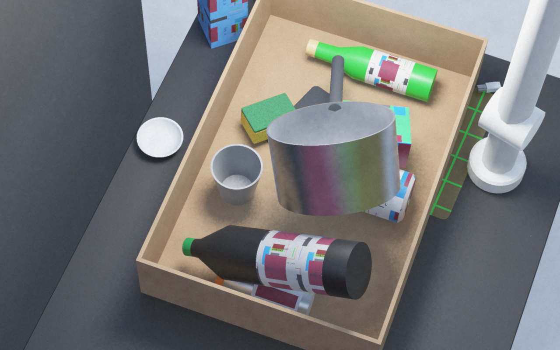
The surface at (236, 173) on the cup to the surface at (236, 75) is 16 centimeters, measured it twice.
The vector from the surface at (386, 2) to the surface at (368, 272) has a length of 128 centimeters.
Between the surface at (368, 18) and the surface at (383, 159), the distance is 39 centimeters.
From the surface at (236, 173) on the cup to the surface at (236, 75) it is 16 centimeters.
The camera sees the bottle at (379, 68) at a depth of 215 centimeters.
